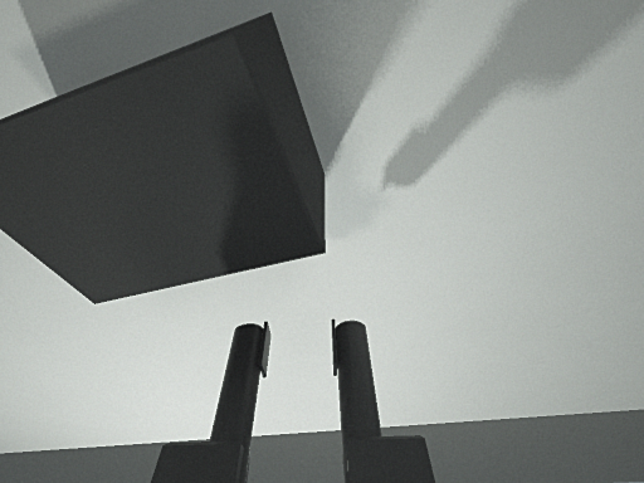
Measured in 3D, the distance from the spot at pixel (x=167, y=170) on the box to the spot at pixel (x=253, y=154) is 2.2 centimeters.
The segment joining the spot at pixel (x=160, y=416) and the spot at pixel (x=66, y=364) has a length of 11.6 centimeters.
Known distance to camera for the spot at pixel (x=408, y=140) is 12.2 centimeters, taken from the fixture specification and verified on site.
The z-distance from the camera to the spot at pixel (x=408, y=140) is 12.2 centimeters.
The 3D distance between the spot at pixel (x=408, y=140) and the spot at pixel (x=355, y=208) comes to 3.8 centimeters.
